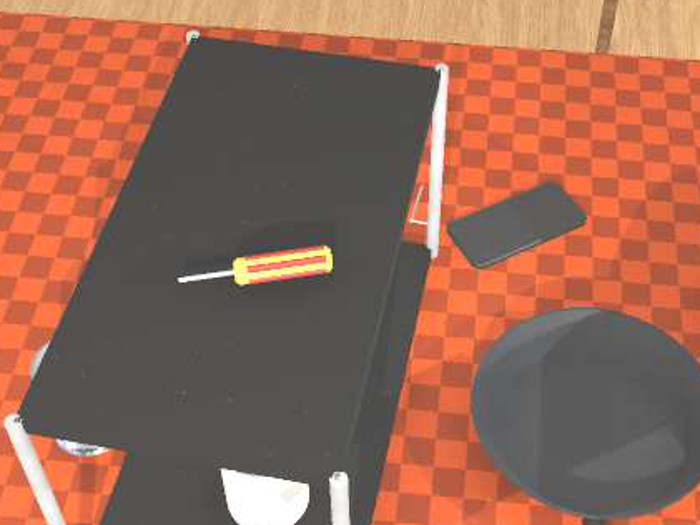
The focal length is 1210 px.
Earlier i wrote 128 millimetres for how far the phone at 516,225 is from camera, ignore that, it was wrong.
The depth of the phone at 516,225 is 1362 millimetres.
